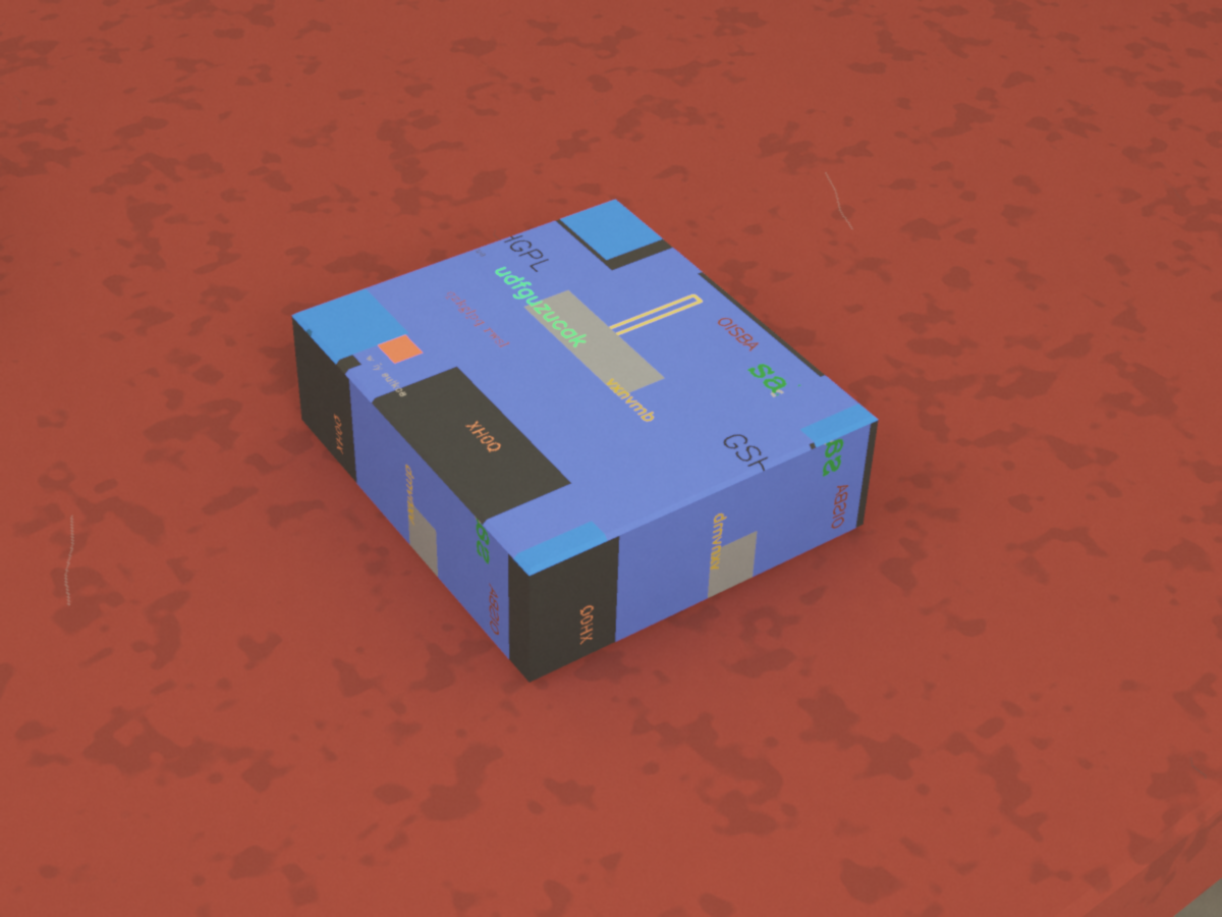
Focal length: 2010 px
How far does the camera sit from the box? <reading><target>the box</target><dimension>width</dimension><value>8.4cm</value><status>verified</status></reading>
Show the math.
True size ≈ 8.4 cm (from the question)
Edges: (383, 512), (769, 329)
Size in the image = √((769 - 383)² + (512 - 329)²) = 427 px
Distance from the camera = focal length · true size / size in the image = 2010 · 8.4 / 427 = 39.5 cm
